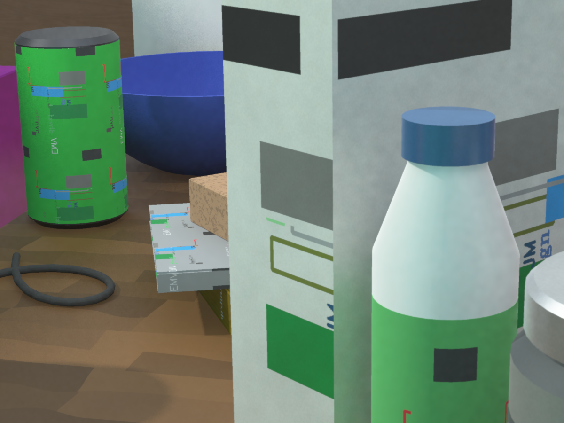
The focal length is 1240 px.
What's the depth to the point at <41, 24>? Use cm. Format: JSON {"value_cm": 444.6}
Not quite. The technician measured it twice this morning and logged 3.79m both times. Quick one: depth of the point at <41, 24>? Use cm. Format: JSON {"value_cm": 379}
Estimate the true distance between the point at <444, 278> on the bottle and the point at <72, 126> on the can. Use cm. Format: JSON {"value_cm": 36.9}
